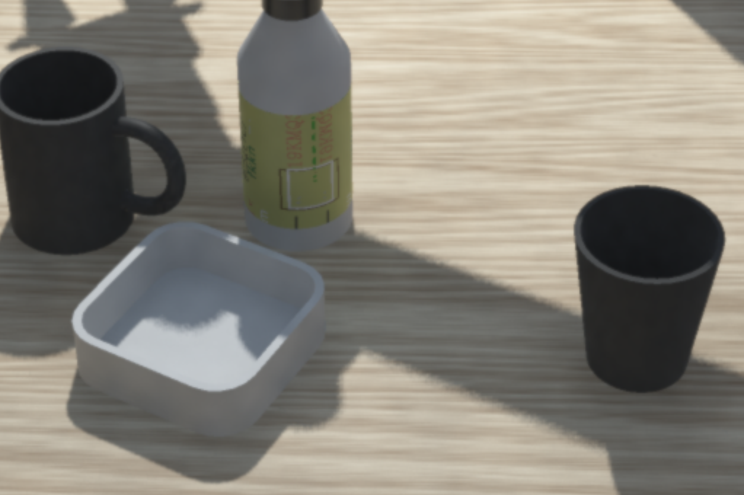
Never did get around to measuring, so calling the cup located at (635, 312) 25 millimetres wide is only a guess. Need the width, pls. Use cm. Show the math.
Distance from the camera ≈ 96.1 cm
Edges: (580, 288), (711, 288)
Span in the image = 711 − 580 = 131 px
Focal length ≈ 2110 px
Physical span = distance from the camera × span in the image ÷ focal length = 96.1 × 131 ÷ 2110 = 6.0 cm
